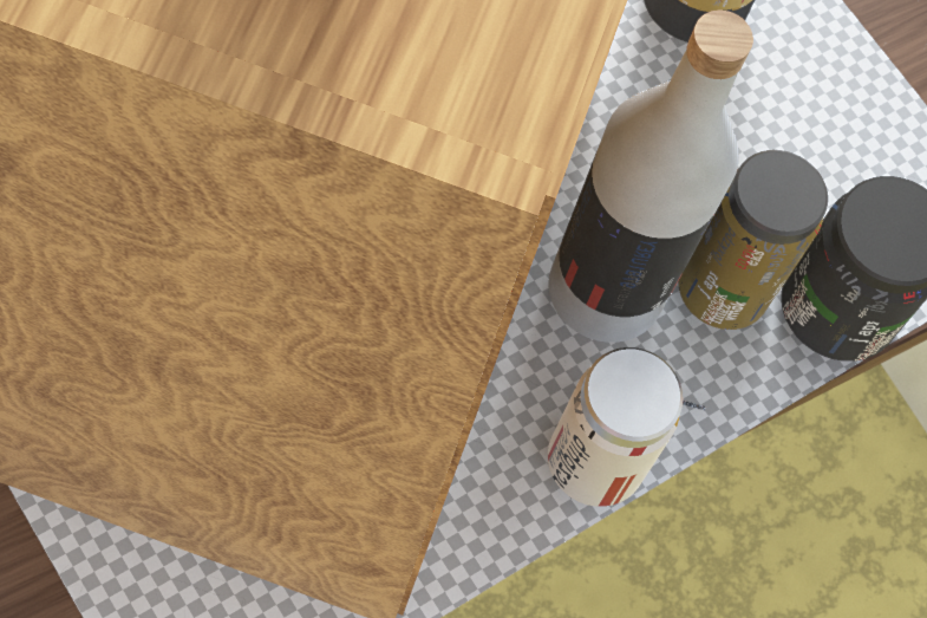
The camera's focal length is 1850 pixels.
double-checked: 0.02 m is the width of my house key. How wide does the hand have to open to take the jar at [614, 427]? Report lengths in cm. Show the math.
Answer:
Distance ≈ 104.0 cm
Edges: (568, 403), (662, 450)
Apparent span = √((662 - 568)² + (450 - 403)²) = 105 px
Actual span = distance × apparent span / focal length = 104.0 × 105 / 1850 = 5.9 cm
